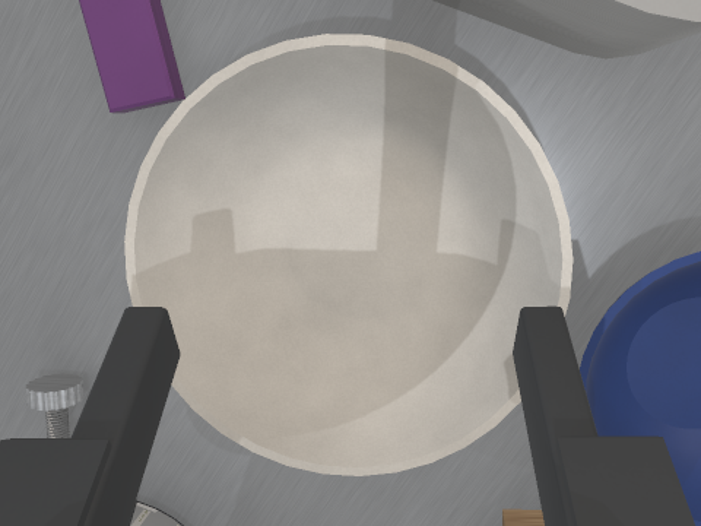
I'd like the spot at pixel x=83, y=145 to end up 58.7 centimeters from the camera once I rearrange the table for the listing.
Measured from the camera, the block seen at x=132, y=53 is 22.9 centimeters away.
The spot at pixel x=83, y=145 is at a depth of 25.1 centimeters.
